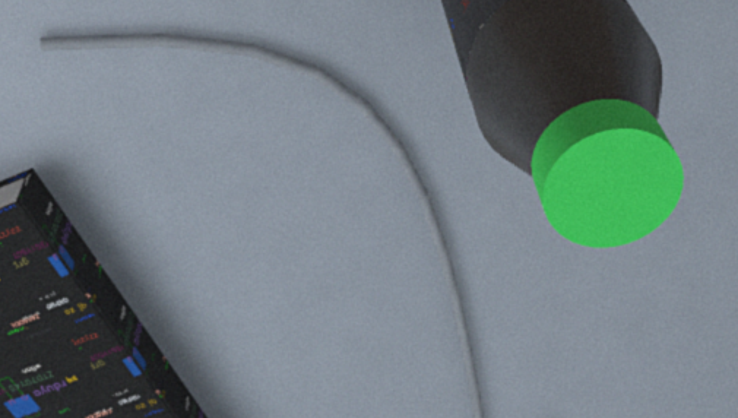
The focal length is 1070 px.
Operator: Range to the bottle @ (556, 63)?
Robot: 24.6 centimeters
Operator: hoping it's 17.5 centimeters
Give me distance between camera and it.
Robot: 24.6 centimeters
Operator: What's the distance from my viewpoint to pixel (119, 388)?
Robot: 41.8 centimeters
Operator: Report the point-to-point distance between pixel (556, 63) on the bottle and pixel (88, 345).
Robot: 23.5 centimeters
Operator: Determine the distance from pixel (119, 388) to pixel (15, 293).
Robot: 5.8 centimeters
